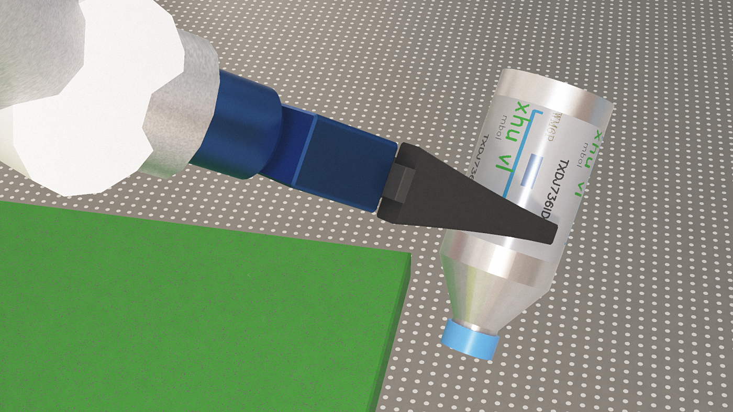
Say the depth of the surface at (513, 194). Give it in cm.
59.7

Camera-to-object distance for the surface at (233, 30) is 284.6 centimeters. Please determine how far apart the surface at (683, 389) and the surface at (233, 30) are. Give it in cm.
147.8

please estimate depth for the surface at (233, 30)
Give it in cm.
284.6

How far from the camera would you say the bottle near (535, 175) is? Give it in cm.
59.6

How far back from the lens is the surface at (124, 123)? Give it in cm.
45.9

